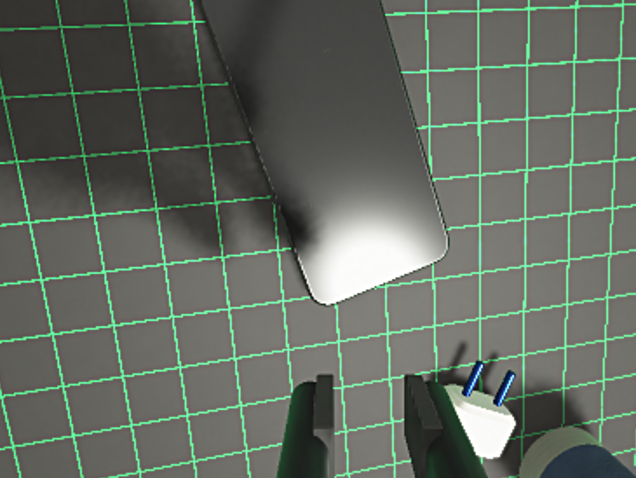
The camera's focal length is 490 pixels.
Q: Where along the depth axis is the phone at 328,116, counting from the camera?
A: 20.1 cm
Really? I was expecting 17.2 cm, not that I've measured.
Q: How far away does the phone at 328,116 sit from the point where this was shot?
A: 20.1 cm
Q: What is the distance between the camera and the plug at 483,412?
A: 23.7 cm
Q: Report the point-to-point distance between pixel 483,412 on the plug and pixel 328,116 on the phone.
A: 15.8 cm
